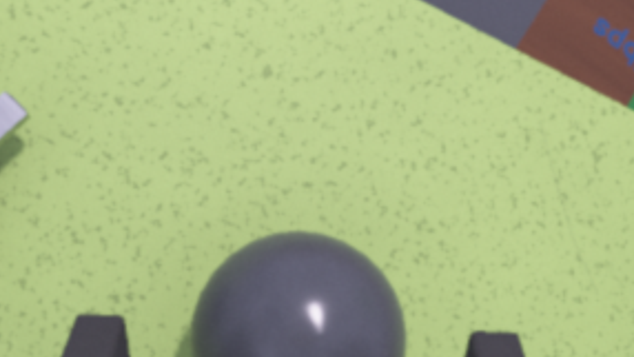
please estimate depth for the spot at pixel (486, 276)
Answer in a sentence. It's roughly 0.184 meters from the lens.
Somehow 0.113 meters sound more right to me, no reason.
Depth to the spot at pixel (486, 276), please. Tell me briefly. Roughly 0.184 meters from the viewpoint.
